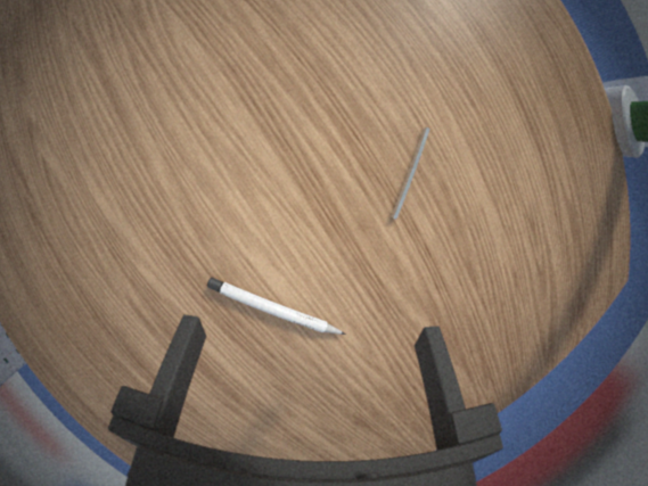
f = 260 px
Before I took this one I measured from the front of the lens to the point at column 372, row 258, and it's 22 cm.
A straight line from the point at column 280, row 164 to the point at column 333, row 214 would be 5.7 cm long.
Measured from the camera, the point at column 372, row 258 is 22 cm away.
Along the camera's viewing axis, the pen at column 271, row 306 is 21.7 cm out.
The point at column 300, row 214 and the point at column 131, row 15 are 27.6 cm apart.
